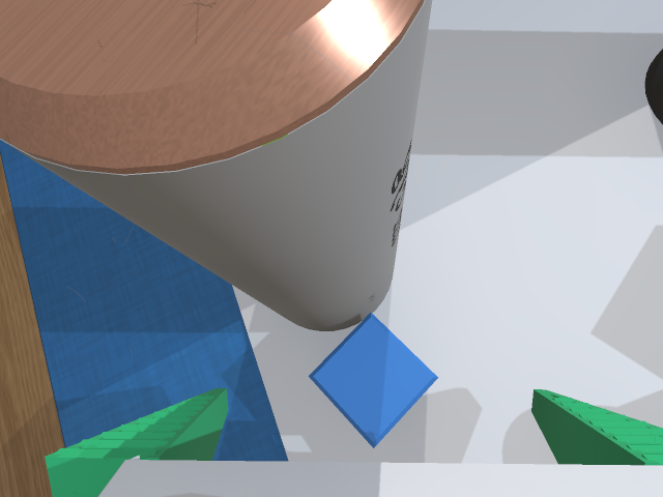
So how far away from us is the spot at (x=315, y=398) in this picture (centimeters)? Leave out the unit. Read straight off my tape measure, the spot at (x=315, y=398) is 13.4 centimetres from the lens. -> 13.4
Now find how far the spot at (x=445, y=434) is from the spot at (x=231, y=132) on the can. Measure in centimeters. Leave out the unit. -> 12.7
